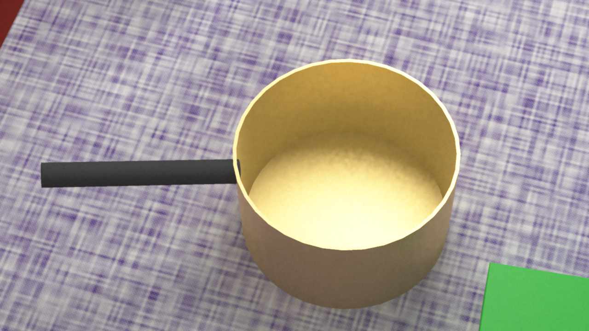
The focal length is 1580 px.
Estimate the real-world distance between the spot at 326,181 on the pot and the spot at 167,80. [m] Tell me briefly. approx 0.2 metres
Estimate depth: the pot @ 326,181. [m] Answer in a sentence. I'd estimate 1.5 metres.
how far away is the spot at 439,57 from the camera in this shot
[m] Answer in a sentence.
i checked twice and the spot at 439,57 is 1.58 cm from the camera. Roughly 1.58 metres. The 1.58 cm figure must have the wrong number or unit.
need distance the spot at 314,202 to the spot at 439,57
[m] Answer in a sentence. I get 0.21 metres.
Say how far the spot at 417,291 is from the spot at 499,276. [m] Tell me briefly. roughly 0.1 metres
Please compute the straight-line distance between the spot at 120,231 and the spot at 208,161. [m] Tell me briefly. approx 0.15 metres
